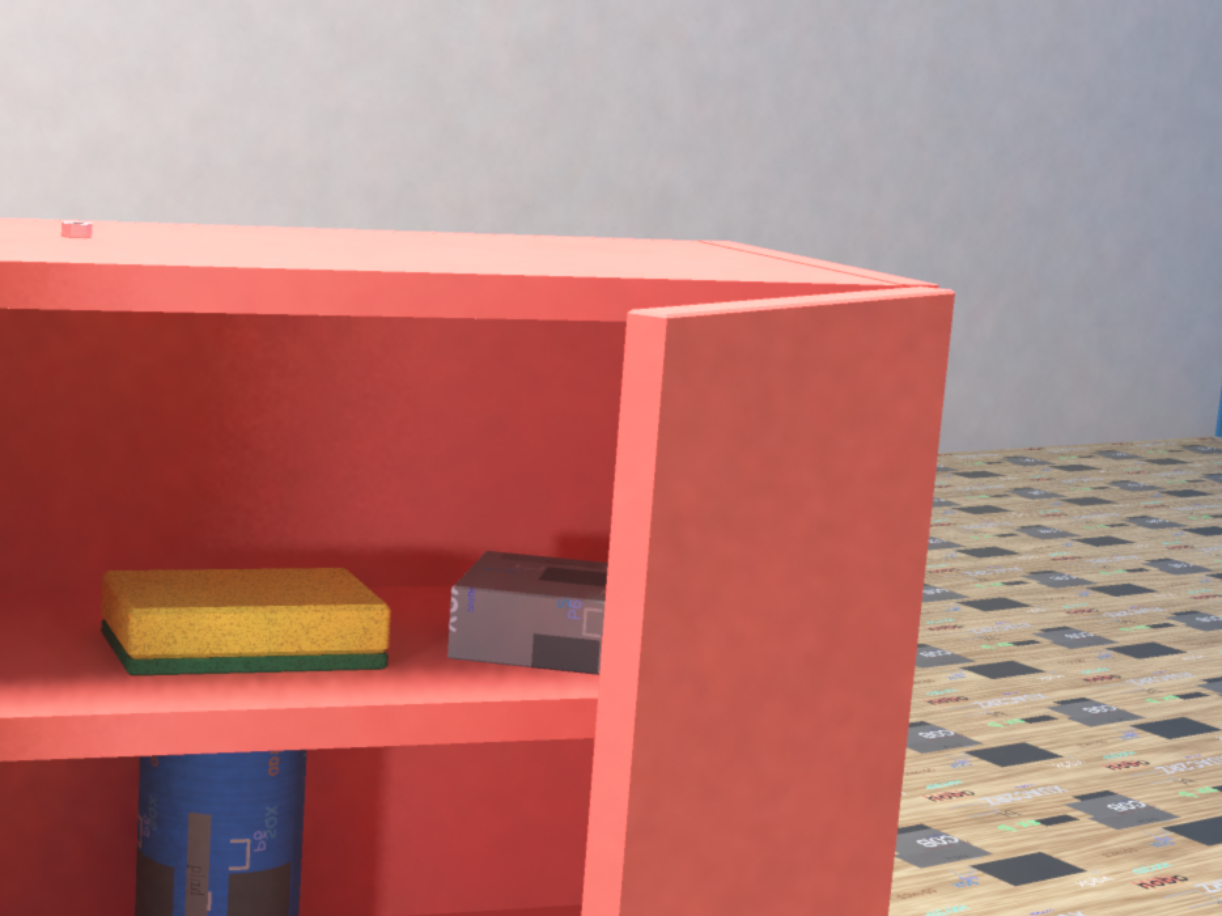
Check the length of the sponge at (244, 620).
Around 0.107 m.

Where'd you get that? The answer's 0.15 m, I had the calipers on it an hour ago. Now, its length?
0.15 m.

